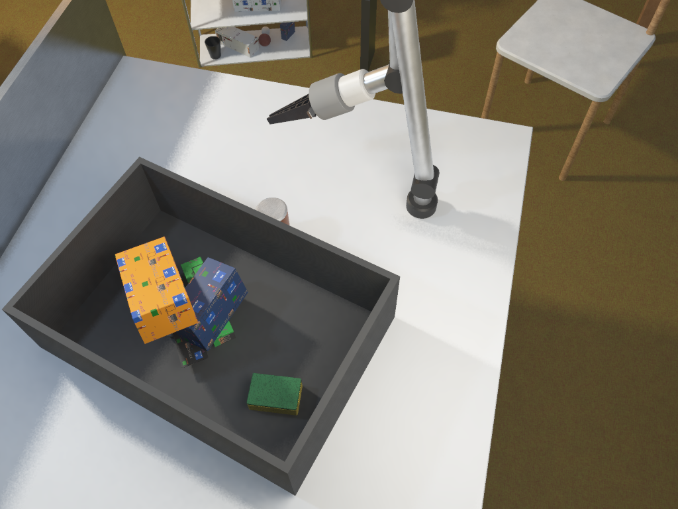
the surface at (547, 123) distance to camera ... 2.74 meters
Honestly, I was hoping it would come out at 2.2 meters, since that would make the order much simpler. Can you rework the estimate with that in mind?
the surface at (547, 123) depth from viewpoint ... 2.74 meters
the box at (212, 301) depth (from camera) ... 1.23 meters
